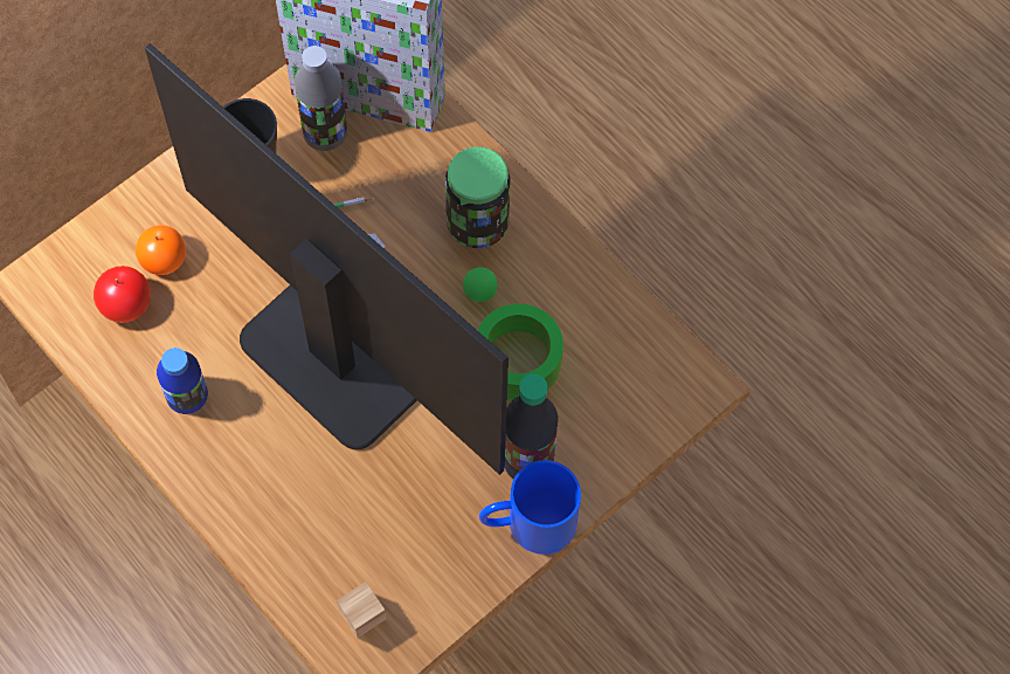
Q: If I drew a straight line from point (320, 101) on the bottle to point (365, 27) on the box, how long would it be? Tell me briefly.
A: roughly 0.4 ft
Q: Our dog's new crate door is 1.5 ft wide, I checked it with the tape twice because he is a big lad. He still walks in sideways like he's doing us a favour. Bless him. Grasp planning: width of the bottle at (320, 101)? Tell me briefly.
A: Around 0.2 ft, I'd say.
